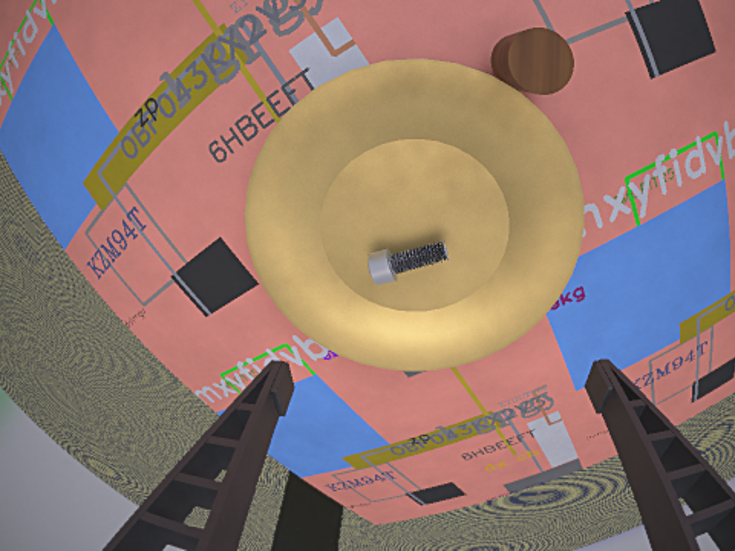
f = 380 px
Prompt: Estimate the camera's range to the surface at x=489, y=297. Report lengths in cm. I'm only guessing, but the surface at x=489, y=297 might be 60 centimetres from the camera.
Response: 21.8 cm

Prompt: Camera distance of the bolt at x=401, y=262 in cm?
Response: 20 cm

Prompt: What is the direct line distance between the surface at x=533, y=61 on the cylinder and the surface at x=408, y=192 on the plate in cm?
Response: 9.2 cm

